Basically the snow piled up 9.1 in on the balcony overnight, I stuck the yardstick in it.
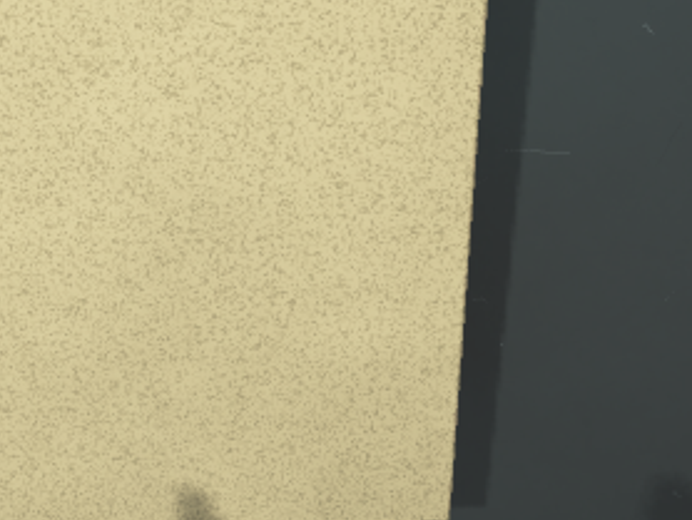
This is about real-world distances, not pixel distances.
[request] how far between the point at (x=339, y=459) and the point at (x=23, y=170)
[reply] 5.3 in.
